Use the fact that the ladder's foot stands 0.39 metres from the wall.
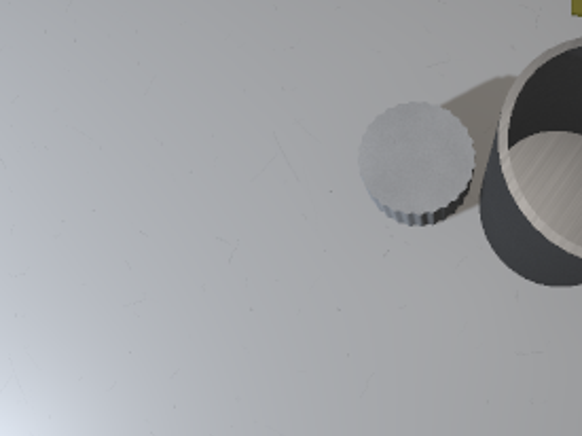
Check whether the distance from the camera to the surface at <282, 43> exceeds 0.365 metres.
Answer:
no
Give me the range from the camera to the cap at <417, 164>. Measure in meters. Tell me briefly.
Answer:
Somewhere near 0.246 metres.
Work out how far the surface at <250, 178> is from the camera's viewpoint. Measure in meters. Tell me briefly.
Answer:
Looks like 0.294 metres.
